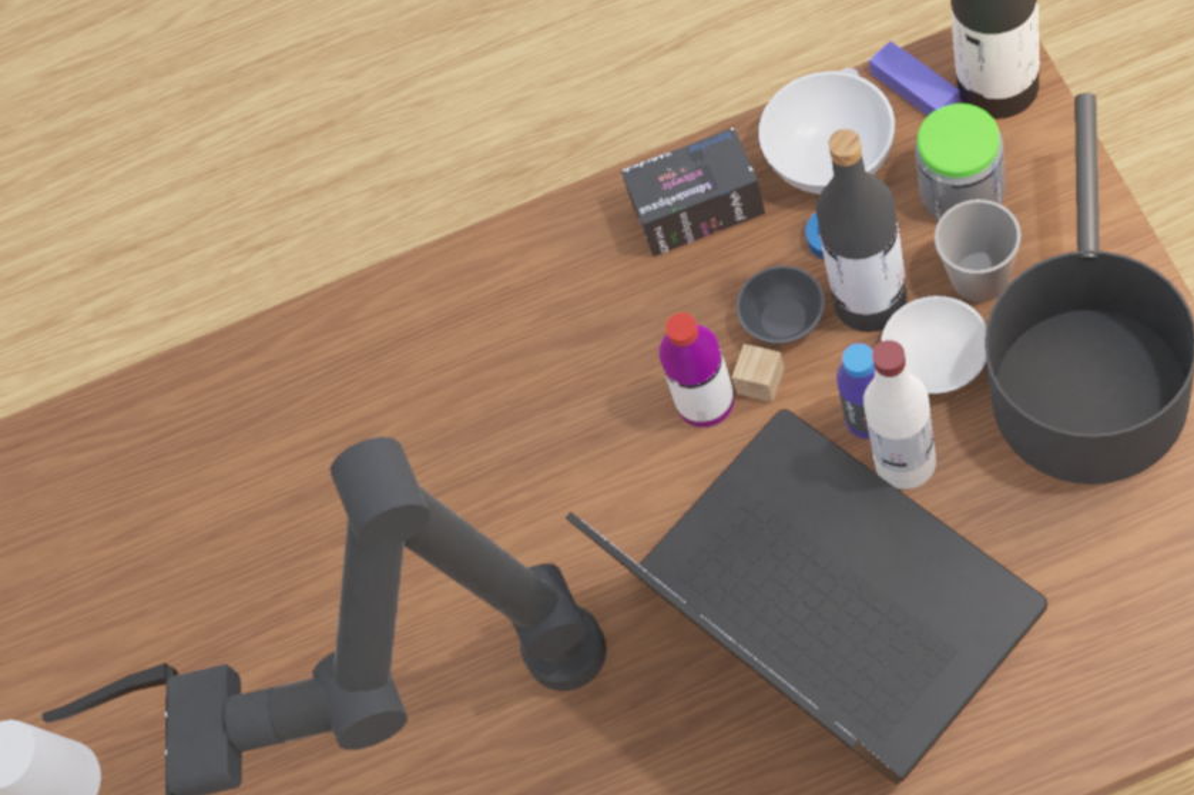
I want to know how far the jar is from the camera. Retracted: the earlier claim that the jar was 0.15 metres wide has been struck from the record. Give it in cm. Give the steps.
Actual span ≈ 8.6 cm
Edge pixels: (916, 165), (1001, 155)
Span in pixels = √((1001 - 916)² + (165 - 155)²) = 86 px
Focal length ≈ 2230 px
Depth = focal length × actual span / span in pixels = 2230 × 8.6 / 86 = 223.0 cm
